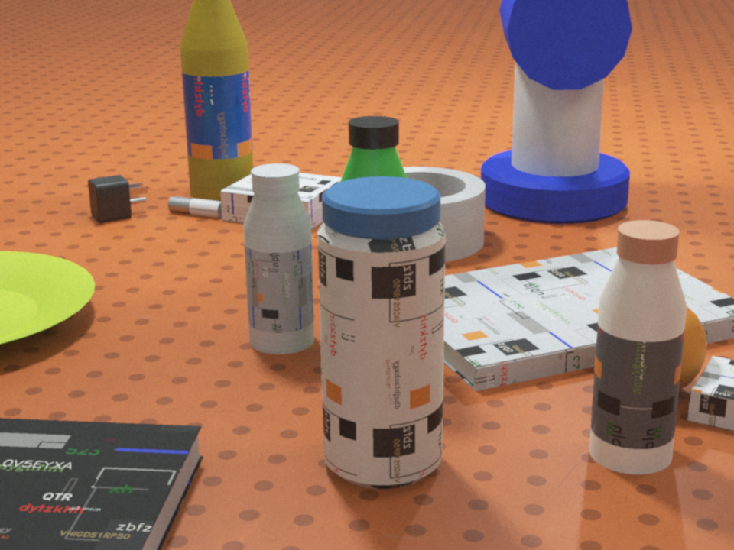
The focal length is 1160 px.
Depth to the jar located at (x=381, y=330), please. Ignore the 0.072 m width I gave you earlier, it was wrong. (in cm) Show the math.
Real size ≈ 6.1 cm
Edge pixels: (320, 332), (443, 332)
Size in the image = 443 − 320 = 123 px
Distance = focal length × real size ÷ size in the image = 1160 × 6.1 ÷ 123 = 57.5 cm
